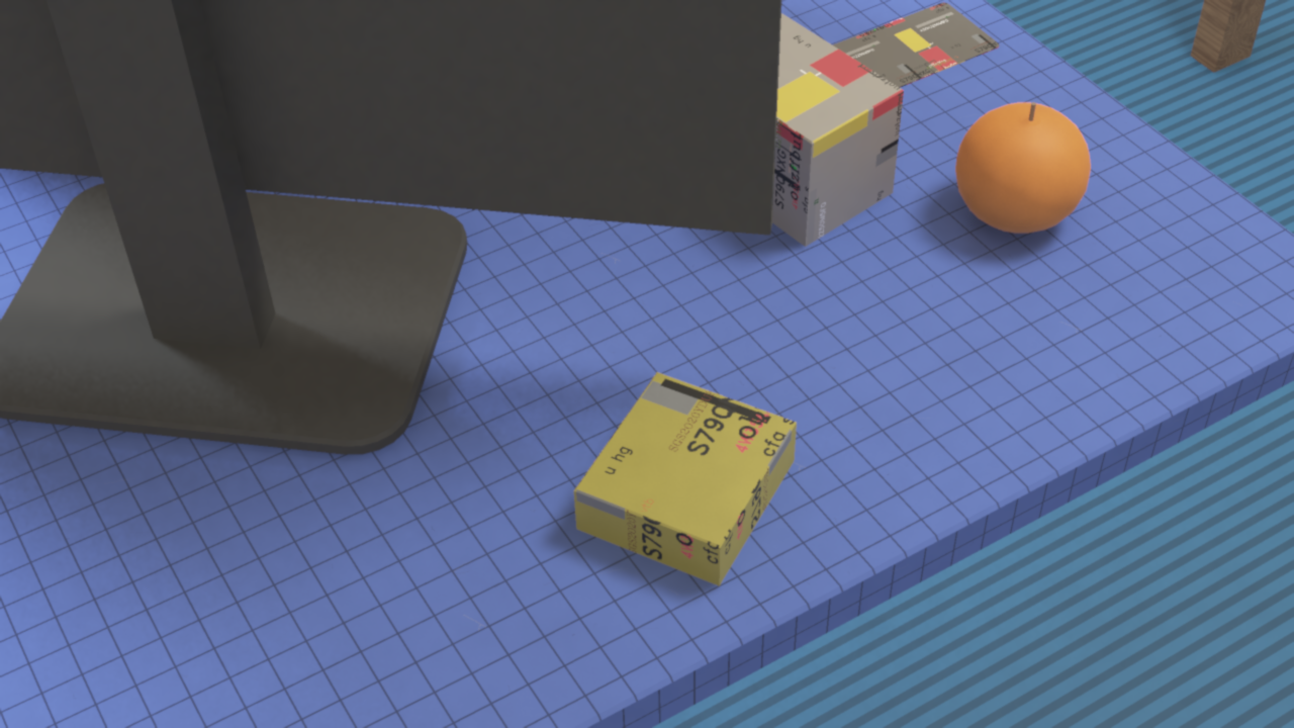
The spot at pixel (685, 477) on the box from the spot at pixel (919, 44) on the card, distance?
0.385 m
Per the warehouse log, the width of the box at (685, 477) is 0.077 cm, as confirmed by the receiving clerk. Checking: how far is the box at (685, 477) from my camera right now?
0.771 m
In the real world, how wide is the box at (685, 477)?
It looks closer to 0.077 m, so I'd double-check that 0.077 cm.
